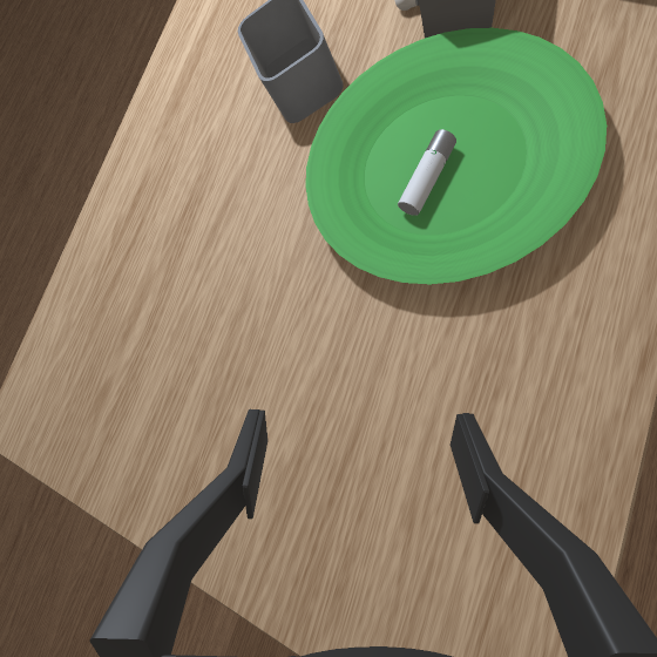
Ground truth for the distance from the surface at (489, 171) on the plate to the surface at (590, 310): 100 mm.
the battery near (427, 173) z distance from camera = 249 mm
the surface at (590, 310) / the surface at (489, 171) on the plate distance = 100 mm
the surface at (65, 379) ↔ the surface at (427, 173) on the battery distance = 318 mm
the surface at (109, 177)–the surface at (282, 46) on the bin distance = 193 mm
